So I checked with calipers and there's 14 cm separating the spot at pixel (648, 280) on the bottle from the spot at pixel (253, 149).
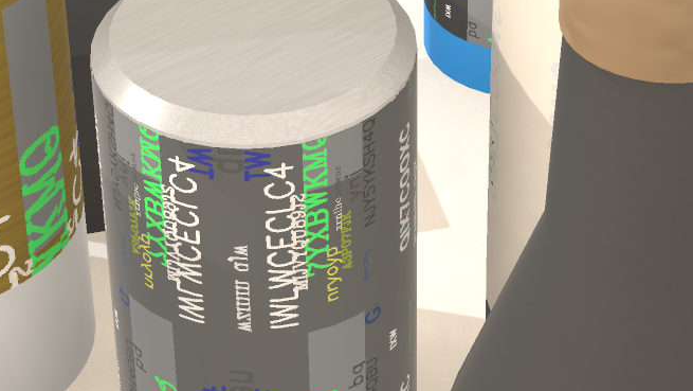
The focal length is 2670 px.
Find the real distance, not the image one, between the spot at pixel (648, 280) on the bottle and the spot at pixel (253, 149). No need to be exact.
14 cm
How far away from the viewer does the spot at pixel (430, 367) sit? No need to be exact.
It's 62 cm away.
